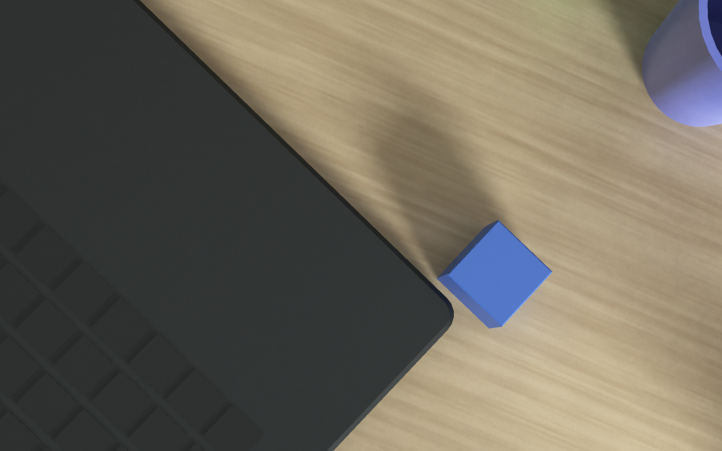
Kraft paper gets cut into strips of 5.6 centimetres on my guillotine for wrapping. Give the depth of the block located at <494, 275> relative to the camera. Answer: 58.1 centimetres or so.
